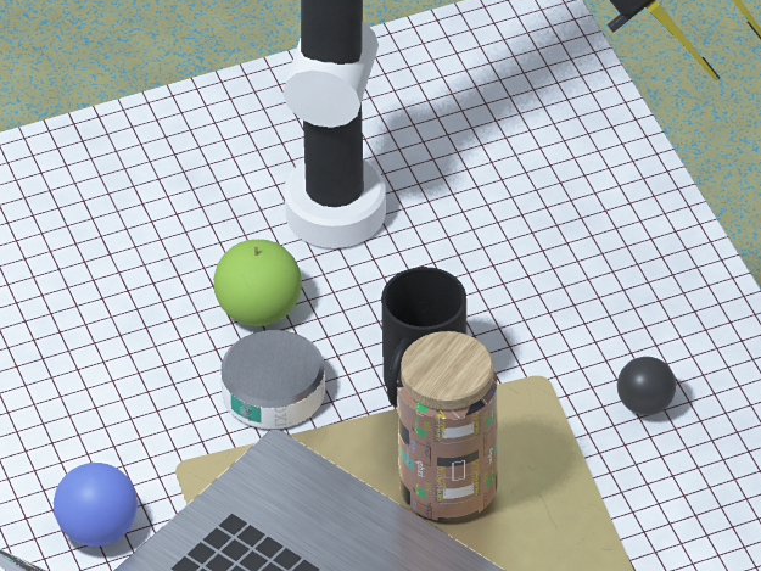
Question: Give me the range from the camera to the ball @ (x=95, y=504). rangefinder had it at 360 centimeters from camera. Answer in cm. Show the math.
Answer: Depth: about 360.0 cm (as stated)
Answer: 360.0 cm
